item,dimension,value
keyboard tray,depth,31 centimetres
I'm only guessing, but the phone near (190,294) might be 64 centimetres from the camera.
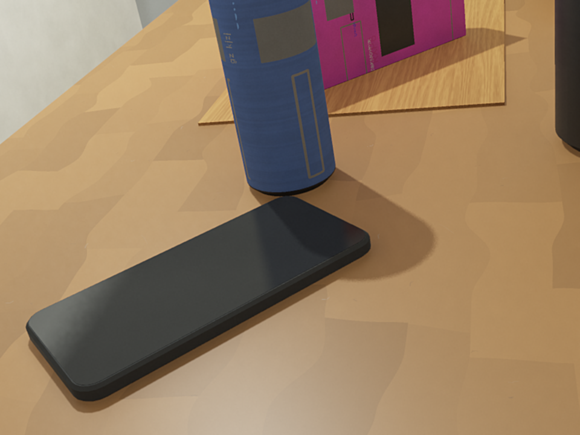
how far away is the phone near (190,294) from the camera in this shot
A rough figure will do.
36 centimetres
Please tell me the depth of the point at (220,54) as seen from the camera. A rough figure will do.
42 centimetres
